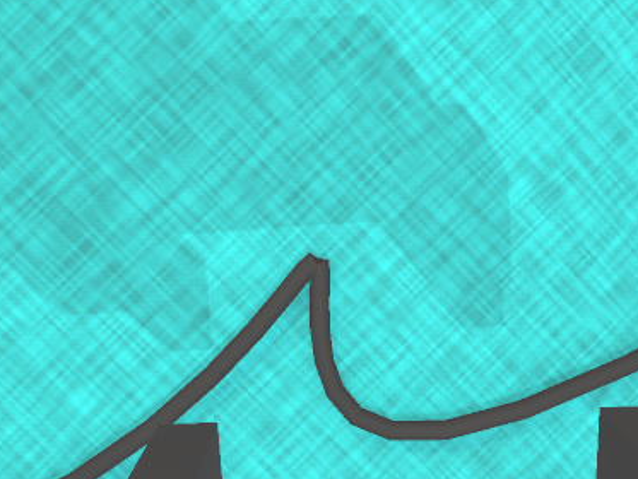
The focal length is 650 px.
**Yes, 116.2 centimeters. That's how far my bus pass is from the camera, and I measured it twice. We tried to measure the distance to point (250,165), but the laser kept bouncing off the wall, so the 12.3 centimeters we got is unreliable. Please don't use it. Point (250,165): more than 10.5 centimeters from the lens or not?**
Yep.

